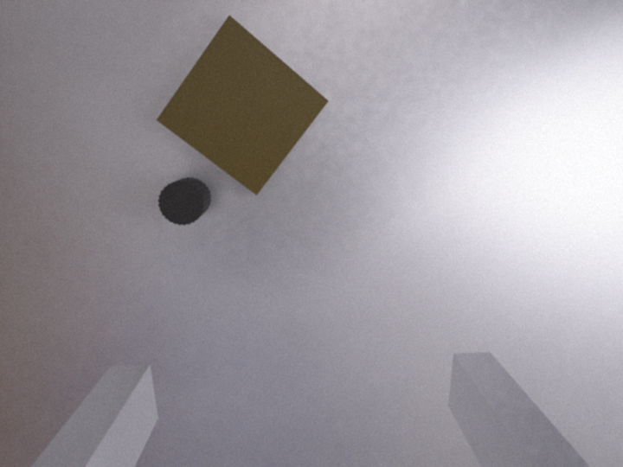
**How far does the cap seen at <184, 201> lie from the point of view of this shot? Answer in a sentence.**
The scene depth at the cap seen at <184, 201> is 0.178 meters.

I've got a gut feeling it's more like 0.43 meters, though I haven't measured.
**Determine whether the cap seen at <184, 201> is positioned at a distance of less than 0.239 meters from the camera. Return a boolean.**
true

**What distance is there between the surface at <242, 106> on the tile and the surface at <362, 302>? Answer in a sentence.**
The surface at <242, 106> on the tile and the surface at <362, 302> are 0.129 meters apart.

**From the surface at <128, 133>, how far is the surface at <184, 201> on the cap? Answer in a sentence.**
Going straight from the surface at <184, 201> on the cap to the surface at <128, 133> covers 0.049 meters.

